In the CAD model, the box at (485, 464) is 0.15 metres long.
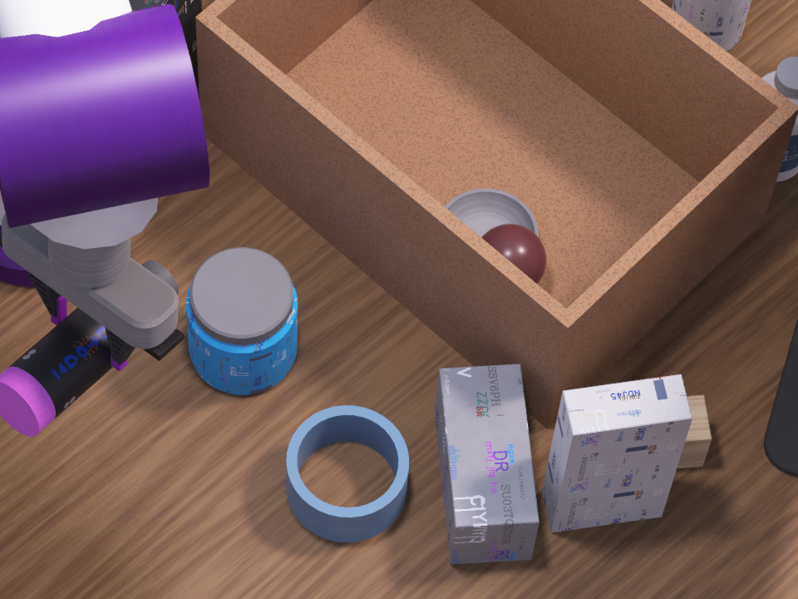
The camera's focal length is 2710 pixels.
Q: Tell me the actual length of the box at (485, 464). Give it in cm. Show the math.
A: Real size ~ 15.0 cm (as stated)
No estimate is needed, so the answer is 15.0 cm.
